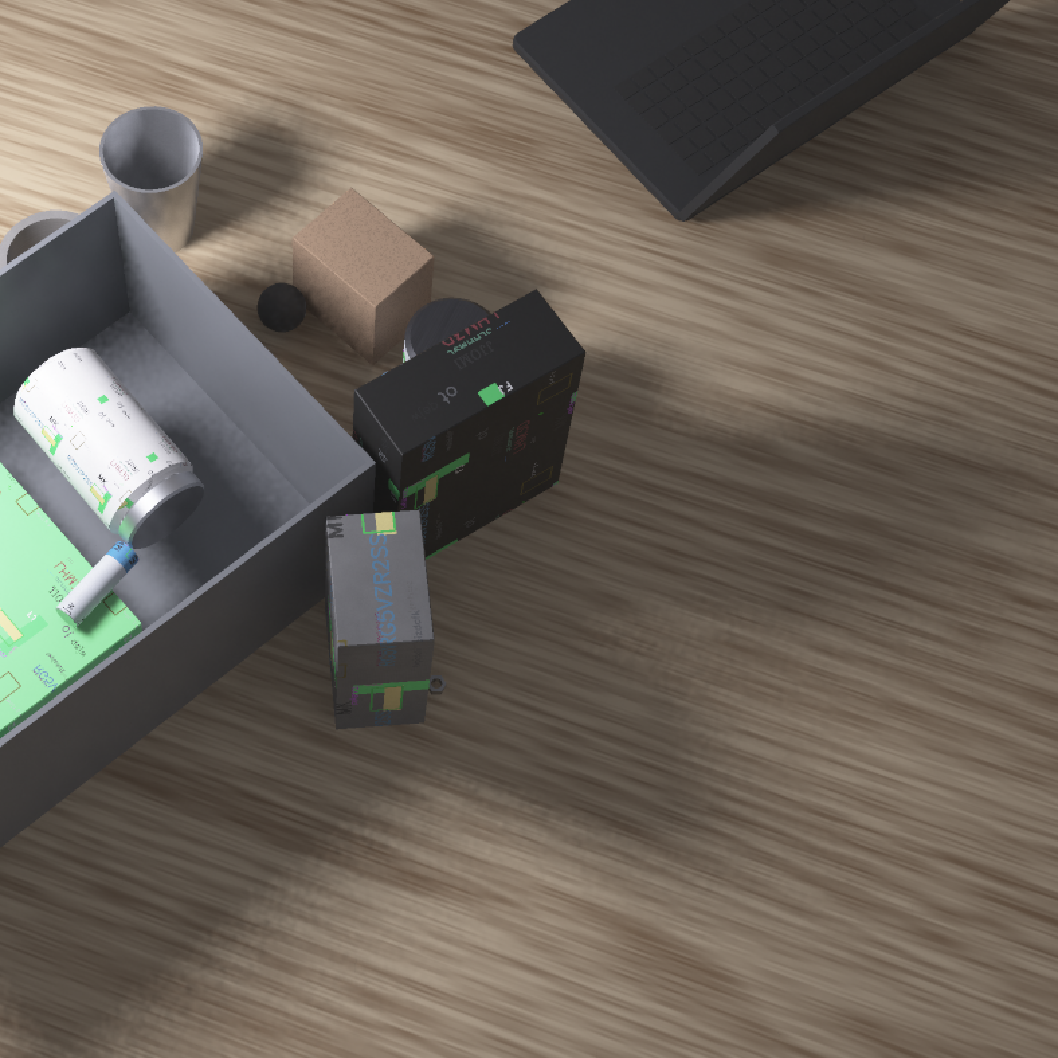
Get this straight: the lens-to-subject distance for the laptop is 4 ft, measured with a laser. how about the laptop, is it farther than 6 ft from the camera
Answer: no
